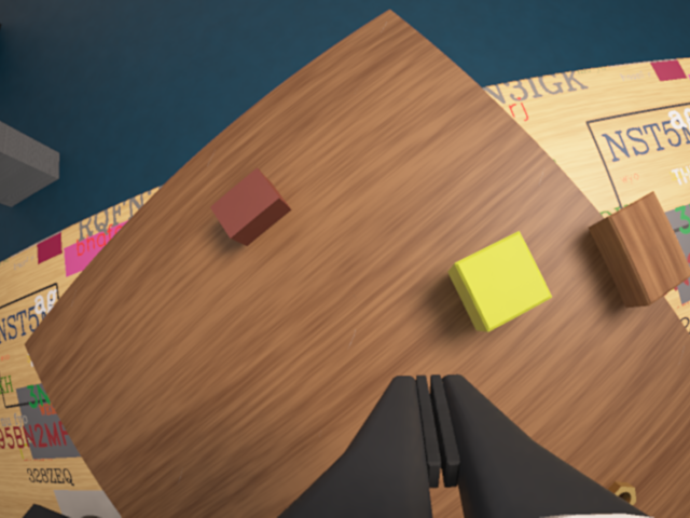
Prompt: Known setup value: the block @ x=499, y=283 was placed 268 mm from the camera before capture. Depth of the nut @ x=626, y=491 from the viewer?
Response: 258 mm

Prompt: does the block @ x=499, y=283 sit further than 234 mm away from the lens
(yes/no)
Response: Yes

